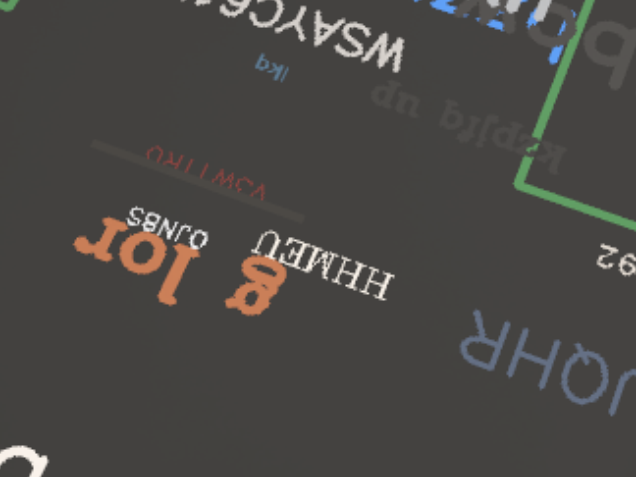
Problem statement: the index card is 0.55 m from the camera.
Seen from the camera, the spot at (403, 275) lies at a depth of 0.181 m.
